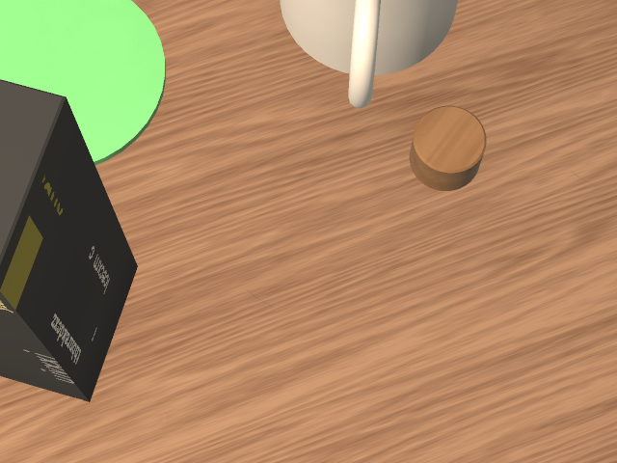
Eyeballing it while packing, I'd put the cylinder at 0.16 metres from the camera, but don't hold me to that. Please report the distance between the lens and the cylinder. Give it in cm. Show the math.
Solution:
True span ≈ 3.1 cm
Edges: (413, 136), (481, 159)
Span in pixels = sqrt((481 - 413)^2 + (159 - 136)^2) = 72 px
Focal length ≈ 1250 px
Depth = focal length * true span / span in pixels = 1250 * 3.1 / 72 = 53.8 cm
